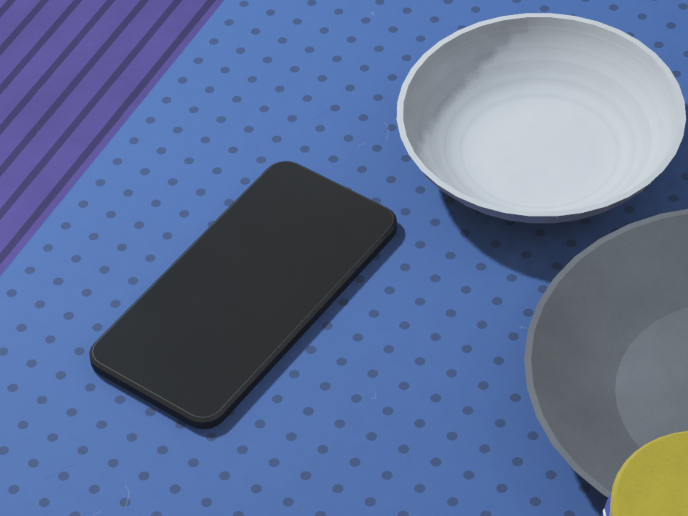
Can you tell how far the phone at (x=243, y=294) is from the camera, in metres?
1.101
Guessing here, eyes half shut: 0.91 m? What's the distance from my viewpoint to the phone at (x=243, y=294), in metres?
1.101
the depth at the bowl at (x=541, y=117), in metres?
1.176
